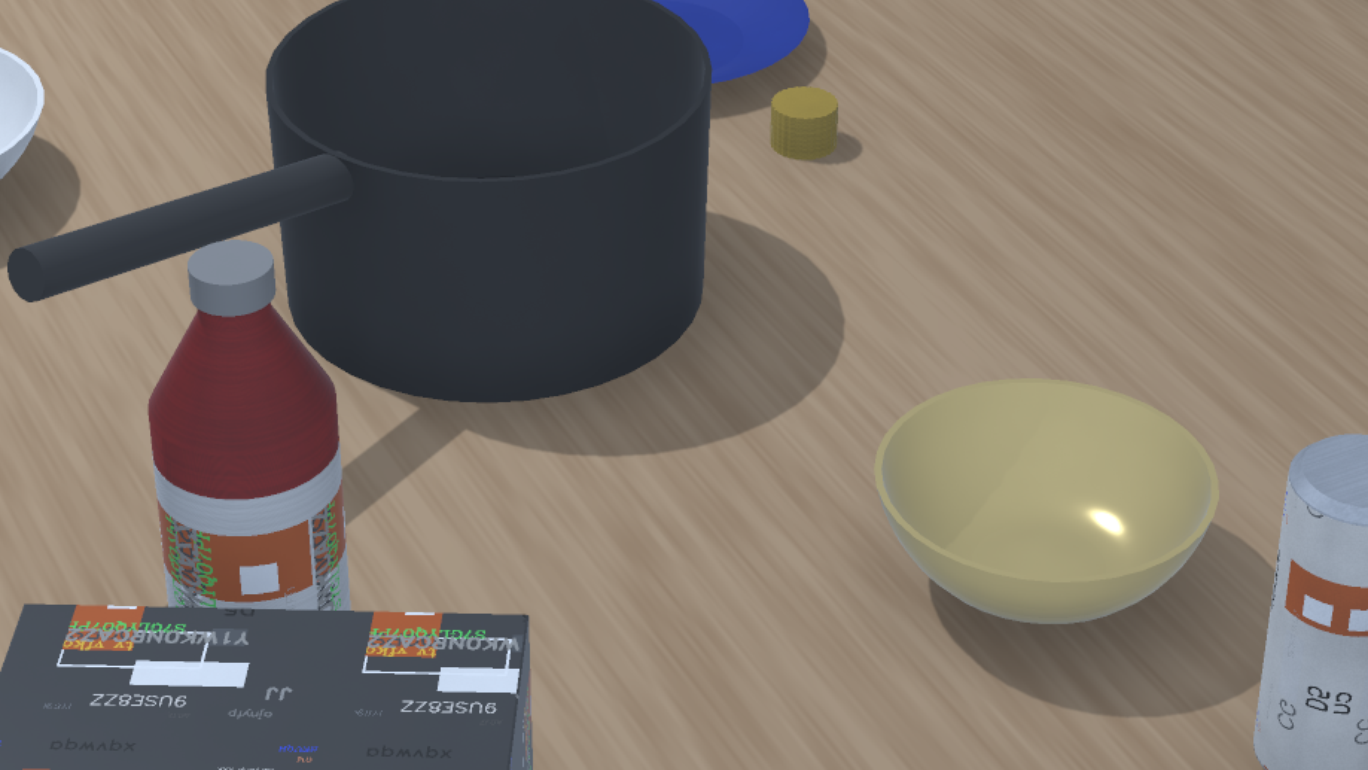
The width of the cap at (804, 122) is 3.3 centimetres.
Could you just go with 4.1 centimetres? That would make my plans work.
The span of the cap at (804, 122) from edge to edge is 3.3 centimetres.
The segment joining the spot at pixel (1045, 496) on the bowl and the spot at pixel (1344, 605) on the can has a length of 21.5 centimetres.
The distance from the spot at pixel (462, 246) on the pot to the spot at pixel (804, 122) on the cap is 27.3 centimetres.
